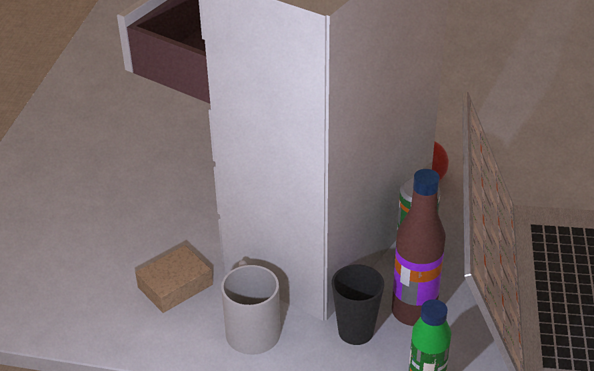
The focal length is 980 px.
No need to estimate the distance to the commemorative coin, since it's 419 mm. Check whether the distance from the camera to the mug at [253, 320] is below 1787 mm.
yes
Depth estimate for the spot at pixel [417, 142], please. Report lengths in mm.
1348 mm
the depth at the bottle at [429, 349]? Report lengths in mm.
1152 mm
